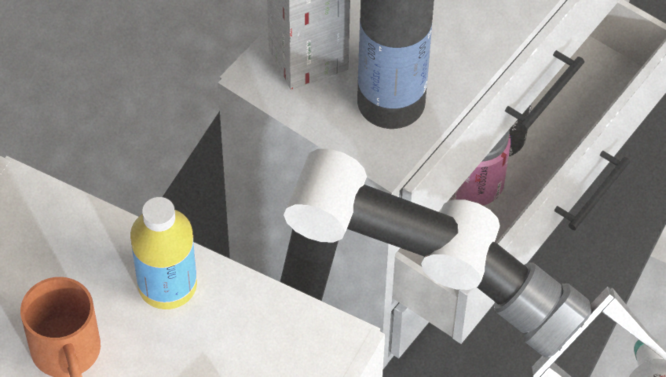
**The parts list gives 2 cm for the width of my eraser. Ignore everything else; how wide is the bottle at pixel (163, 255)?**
Something like 6 cm.

